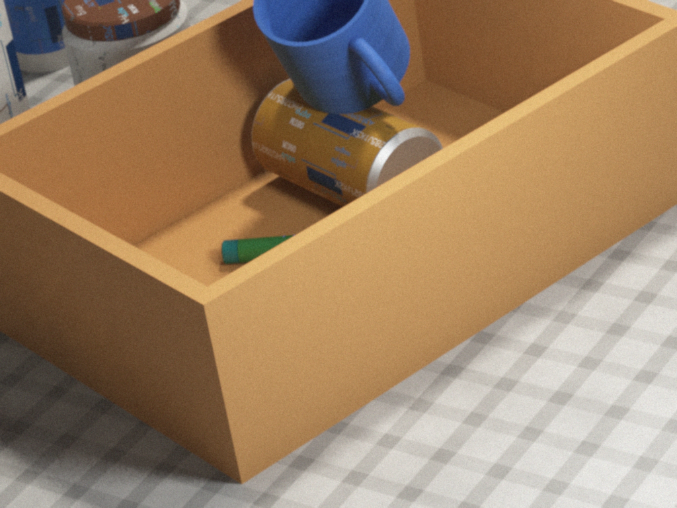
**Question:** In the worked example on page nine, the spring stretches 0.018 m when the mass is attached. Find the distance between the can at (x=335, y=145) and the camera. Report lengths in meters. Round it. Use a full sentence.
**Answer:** The camera sees the can at (x=335, y=145) at a depth of 1.5 m.

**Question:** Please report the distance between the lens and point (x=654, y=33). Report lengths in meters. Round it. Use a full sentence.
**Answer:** In camera coordinates, point (x=654, y=33) has a depth of 1.4 m.

